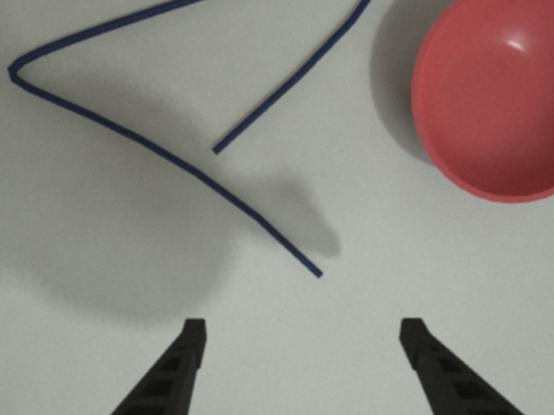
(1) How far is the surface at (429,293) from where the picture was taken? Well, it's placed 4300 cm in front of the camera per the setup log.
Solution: I think there's been a mix-up: it looks like 19.6 cm, not 4300 cm.
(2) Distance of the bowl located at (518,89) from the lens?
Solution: Roughly 19 cm from the viewpoint.
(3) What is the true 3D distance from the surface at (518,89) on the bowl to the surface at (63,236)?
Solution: Close to 22.1 cm.
